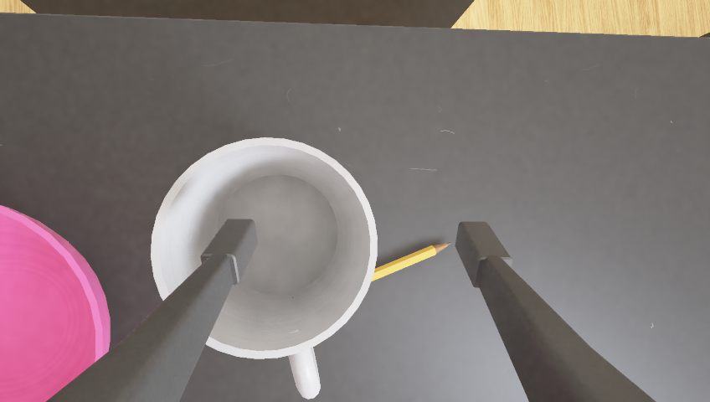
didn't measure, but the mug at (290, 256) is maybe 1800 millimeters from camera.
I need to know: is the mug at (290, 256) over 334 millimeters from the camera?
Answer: Nope.
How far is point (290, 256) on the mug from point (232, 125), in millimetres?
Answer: 96 millimeters.
